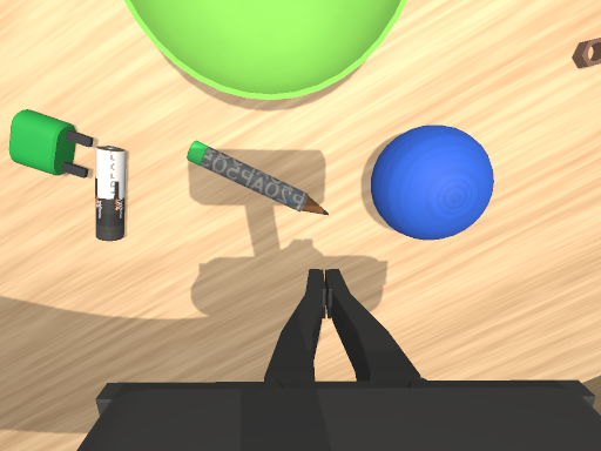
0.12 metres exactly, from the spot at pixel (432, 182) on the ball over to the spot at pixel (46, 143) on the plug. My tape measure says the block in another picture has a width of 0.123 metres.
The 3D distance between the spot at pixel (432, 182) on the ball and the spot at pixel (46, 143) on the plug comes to 0.12 metres.
